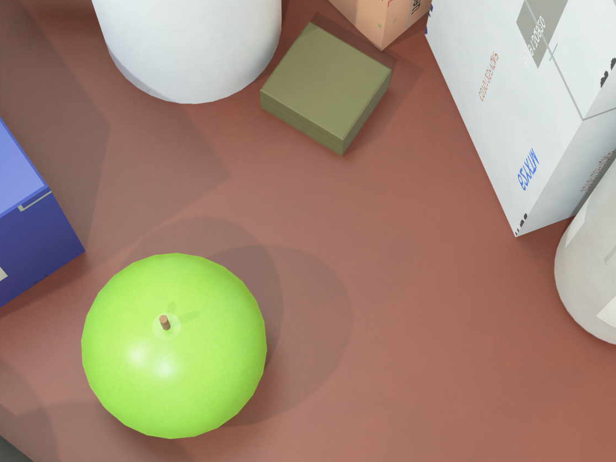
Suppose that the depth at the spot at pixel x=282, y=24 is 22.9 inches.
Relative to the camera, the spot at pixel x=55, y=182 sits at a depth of 22 inches.
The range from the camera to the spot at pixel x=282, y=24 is 22.9 inches.
